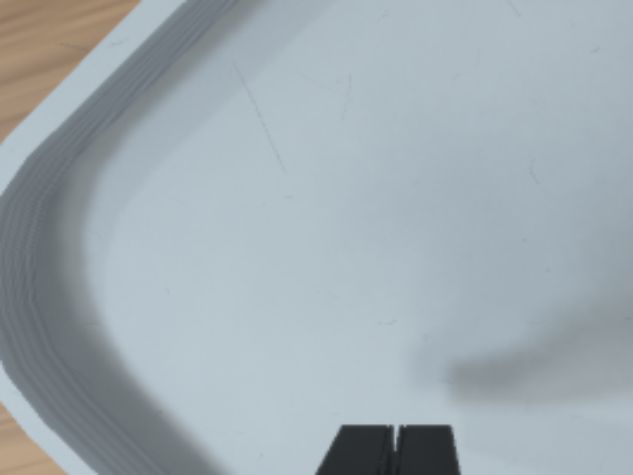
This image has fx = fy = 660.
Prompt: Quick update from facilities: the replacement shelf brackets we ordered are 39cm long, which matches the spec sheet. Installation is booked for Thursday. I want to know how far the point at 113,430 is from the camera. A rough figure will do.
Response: 16cm

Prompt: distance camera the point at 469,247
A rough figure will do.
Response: 14cm

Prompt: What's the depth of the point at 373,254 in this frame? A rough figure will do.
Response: 15cm

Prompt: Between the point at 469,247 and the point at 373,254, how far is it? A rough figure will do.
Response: 2cm

